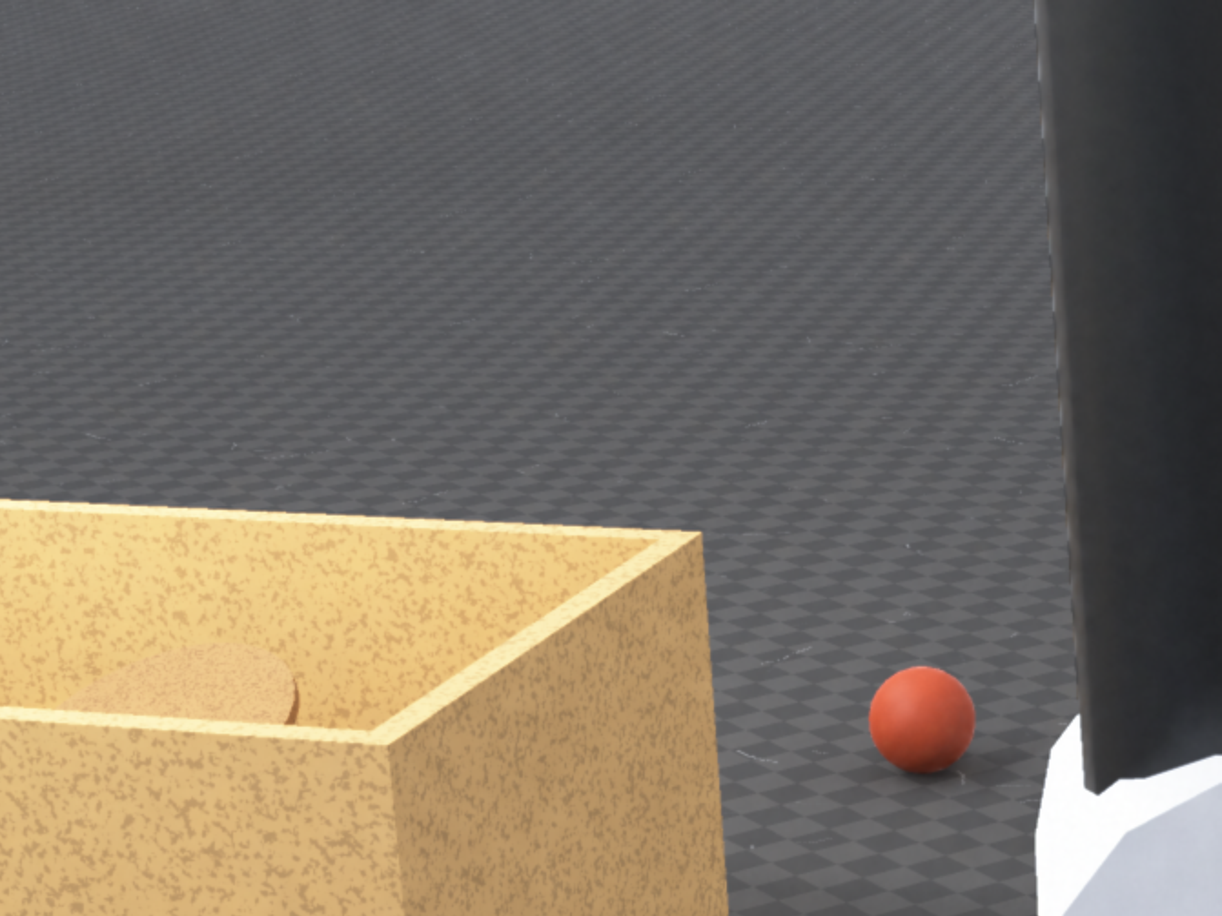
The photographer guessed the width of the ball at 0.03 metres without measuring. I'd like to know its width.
It measures about 0.04 metres.
